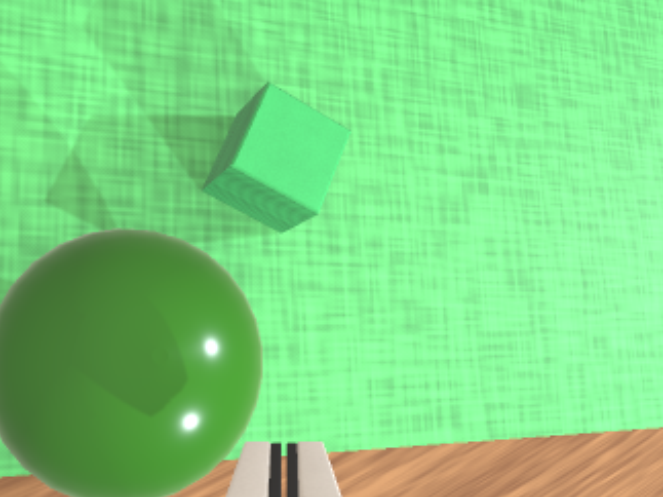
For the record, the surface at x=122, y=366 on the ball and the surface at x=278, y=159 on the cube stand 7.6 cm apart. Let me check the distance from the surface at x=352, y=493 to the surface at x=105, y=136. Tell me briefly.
It comes to 11.9 cm.
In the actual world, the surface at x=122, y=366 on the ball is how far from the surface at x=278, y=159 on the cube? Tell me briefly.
Straight line: 7.6 cm.
